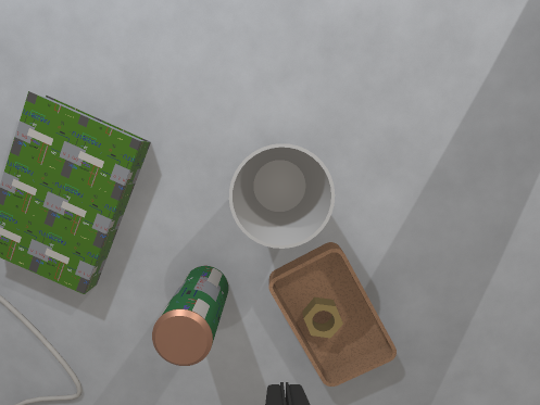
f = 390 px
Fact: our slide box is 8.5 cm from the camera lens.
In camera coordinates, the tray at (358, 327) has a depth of 46 cm.
